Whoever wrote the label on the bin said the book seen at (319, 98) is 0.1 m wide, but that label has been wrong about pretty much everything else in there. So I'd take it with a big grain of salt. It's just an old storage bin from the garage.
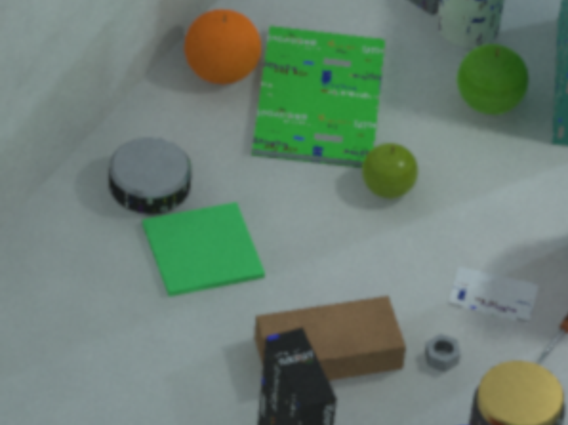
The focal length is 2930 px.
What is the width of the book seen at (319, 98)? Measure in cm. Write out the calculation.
Distance from the camera ≈ 318.7 cm
Edges: (262, 90), (378, 104)
Size in pixels = sqrt((378 - 262)^2 + (104 - 90)^2) = 117 px
Real size = distance from the camera * size in pixels / focal length = 318.7 * 117 / 2930 = 12.7 cm
